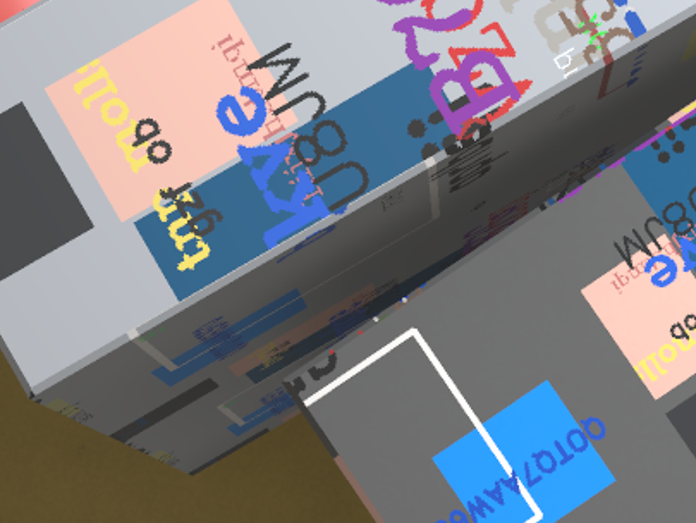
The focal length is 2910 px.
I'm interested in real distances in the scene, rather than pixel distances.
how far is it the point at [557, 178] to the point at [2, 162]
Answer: 3.7 inches
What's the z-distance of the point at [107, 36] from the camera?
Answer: 12.1 inches
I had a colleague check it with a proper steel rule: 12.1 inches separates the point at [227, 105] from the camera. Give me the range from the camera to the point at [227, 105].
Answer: 12.1 inches
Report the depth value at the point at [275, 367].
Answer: 15.8 inches
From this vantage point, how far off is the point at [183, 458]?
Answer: 17.7 inches
